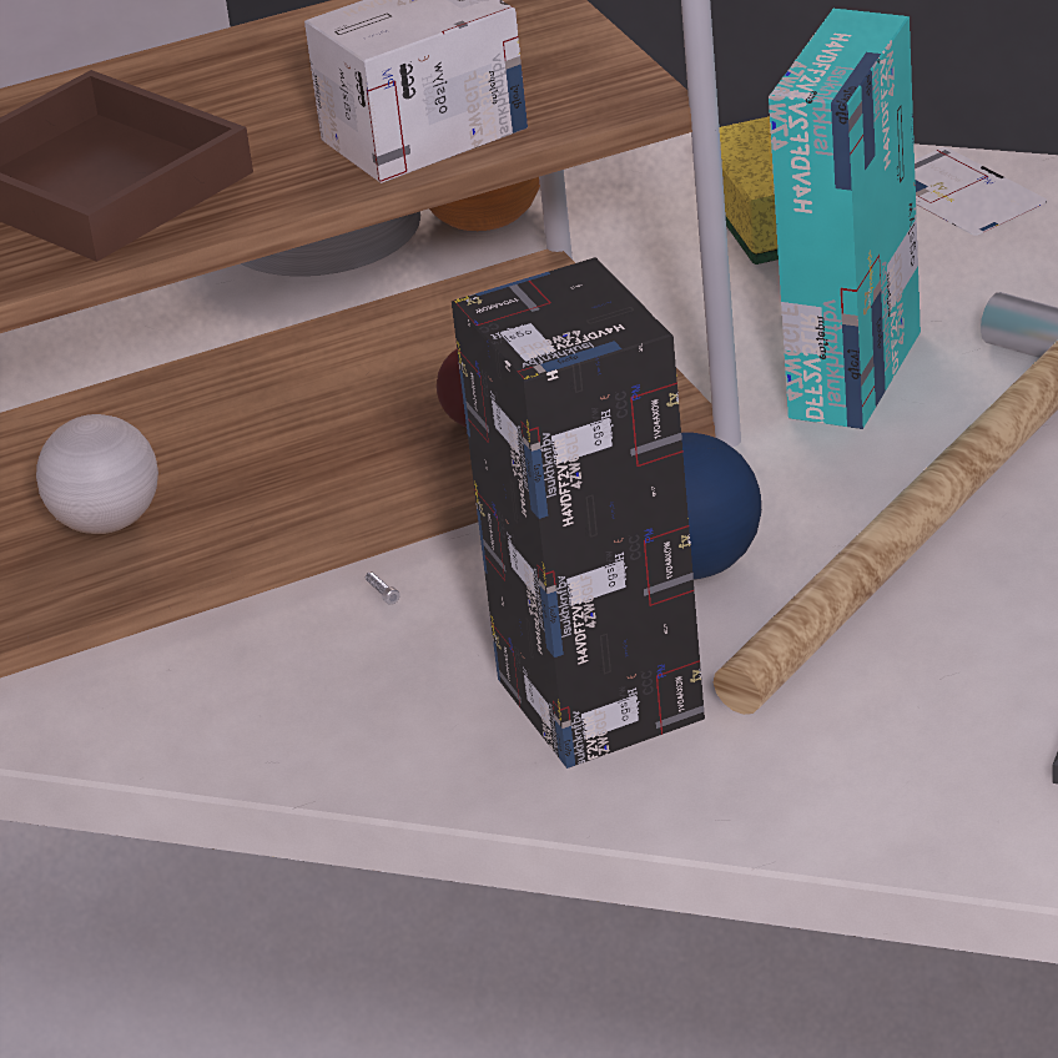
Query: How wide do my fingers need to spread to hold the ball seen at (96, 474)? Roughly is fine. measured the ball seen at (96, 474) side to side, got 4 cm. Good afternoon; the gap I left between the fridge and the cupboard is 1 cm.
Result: 4 cm
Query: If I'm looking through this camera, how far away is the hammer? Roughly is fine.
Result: 118 cm
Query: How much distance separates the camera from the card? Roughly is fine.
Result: 137 cm
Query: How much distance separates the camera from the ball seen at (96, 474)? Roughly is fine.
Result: 117 cm
